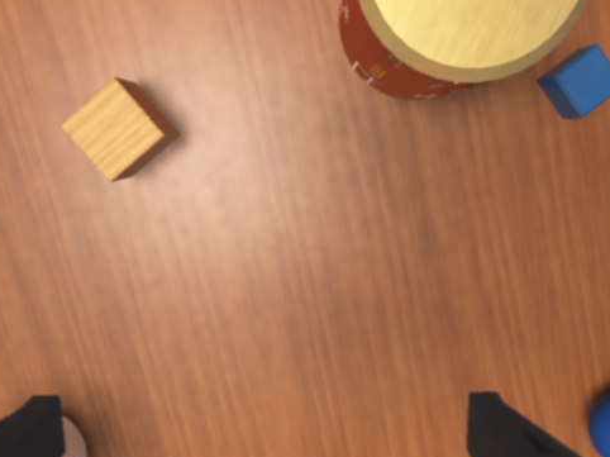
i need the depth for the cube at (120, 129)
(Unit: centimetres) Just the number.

25.9

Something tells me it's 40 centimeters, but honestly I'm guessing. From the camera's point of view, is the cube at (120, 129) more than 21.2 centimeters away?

yes

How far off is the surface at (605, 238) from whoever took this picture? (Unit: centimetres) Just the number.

29.7

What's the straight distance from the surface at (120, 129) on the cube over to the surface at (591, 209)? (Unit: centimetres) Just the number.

23.2

